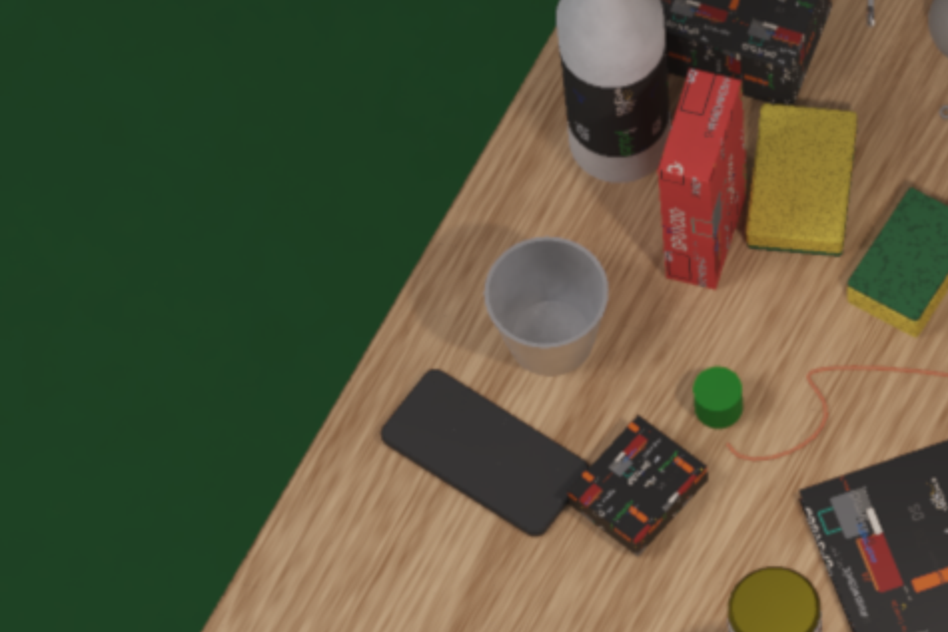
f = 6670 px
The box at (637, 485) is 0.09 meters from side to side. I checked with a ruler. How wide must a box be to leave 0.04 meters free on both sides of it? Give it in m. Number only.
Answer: 0.17
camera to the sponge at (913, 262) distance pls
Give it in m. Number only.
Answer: 5.2
